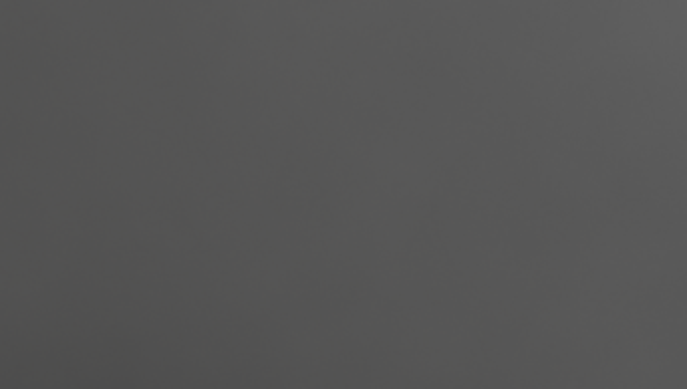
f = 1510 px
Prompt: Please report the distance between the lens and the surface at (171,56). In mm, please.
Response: 289

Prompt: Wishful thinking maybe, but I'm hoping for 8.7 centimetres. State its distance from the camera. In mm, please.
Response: 289

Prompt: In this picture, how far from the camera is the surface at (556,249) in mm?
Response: 287

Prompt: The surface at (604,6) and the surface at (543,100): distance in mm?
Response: 21

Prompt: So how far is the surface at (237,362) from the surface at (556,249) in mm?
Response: 70

